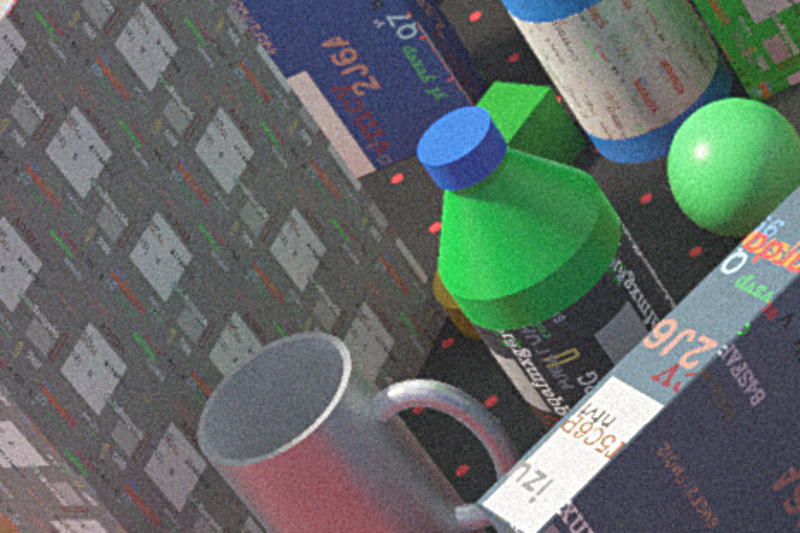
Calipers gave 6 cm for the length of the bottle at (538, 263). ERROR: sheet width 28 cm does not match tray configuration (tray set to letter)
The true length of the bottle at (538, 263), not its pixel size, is 6 cm.
